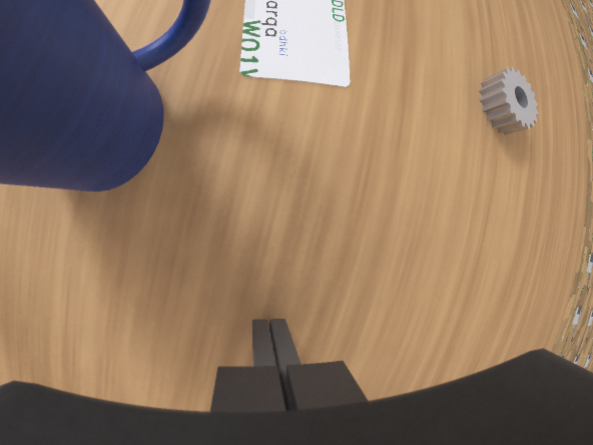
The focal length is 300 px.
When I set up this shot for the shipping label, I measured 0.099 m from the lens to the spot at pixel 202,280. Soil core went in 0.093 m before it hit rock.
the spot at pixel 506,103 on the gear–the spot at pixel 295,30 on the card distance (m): 0.096
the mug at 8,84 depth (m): 0.023
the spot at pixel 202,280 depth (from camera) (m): 0.099
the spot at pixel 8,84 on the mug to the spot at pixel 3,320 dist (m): 0.13
